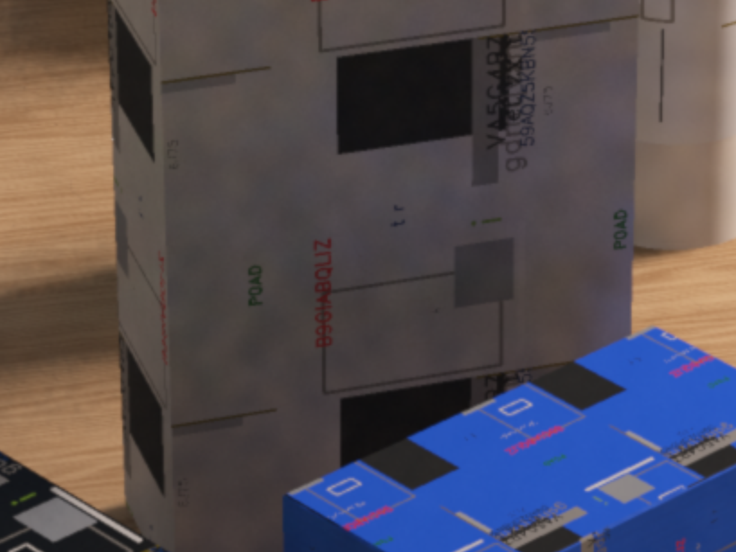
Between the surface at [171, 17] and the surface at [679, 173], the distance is 1 ft.
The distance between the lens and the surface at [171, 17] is 4.6 ft.
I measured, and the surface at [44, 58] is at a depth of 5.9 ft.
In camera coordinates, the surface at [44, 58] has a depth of 5.9 ft.
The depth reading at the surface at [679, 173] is 5.4 ft.
